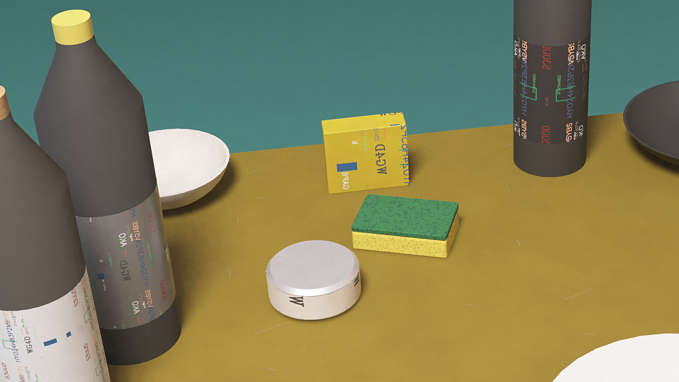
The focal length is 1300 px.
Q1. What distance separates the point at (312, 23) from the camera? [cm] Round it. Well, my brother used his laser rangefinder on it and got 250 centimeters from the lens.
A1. 250 centimeters

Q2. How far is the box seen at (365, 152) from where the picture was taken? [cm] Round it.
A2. approximately 105 centimeters

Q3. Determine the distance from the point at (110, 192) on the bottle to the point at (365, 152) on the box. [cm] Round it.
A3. approximately 28 centimeters

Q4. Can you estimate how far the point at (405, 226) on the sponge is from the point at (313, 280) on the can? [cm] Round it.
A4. approximately 10 centimeters

